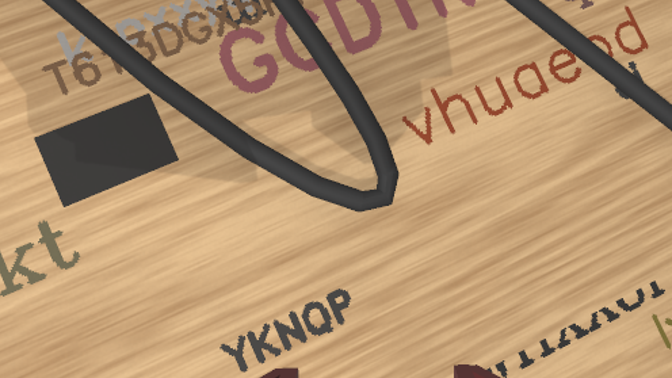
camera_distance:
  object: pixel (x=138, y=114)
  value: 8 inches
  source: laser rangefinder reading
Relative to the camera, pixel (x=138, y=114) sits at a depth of 8 inches.
